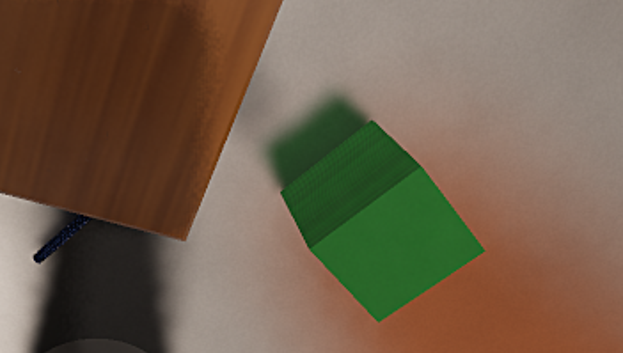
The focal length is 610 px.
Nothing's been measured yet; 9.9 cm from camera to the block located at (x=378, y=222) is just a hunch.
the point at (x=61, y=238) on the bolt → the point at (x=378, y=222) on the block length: 7.5 cm
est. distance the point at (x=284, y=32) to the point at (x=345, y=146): 3.1 cm
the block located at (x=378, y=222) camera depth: 13.5 cm
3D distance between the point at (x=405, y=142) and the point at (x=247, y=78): 5.7 cm
